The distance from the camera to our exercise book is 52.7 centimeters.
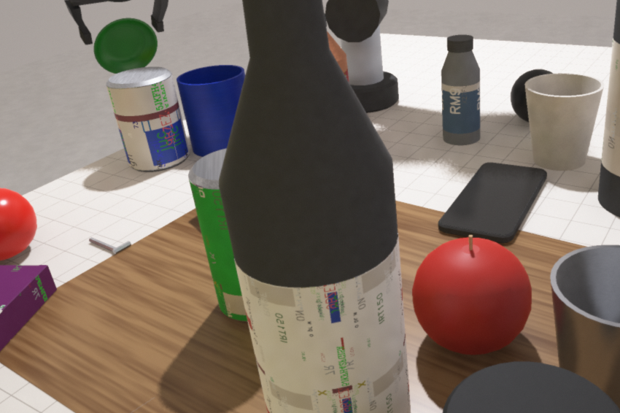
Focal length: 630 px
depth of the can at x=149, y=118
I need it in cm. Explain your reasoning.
Physical size ~ 7.2 cm
Endpoints: (118, 126), (180, 112)
Size in the image = sqrt((180 - 118)**2 + (126 - 112)**2) = 64 px
Distance = focal length * physical size / size in the image = 630 * 7.2 / 64 = 70.9 cm
